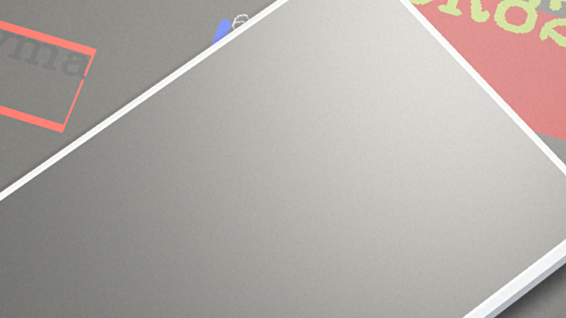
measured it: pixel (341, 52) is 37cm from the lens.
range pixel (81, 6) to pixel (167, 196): 4cm
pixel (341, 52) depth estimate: 37cm
